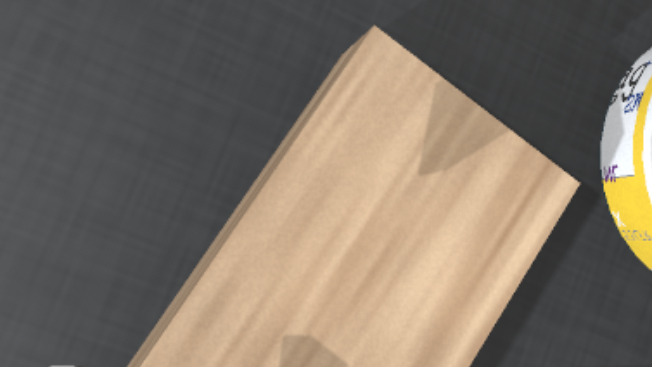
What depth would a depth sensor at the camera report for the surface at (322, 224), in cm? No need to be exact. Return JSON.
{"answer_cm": 18}

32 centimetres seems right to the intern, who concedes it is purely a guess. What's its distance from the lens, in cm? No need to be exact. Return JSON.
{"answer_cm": 18}

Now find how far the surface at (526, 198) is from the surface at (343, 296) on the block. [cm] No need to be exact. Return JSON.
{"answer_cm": 5}

